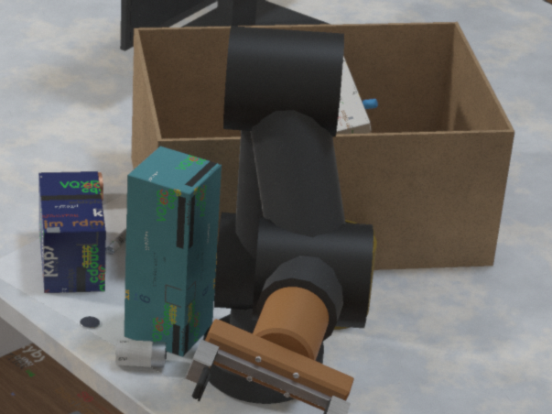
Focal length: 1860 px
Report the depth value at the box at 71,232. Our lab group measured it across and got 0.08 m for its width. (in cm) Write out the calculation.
Physical span = 8.0 cm (your figure)
Edges: (39, 233), (105, 231)
Span in pixels = sqrt((105 - 39)^2 + (233 - 231)^2) = 66 px
Depth = focal length * physical span / span in pixels = 1860 * 8.0 / 66 = 225.5 cm
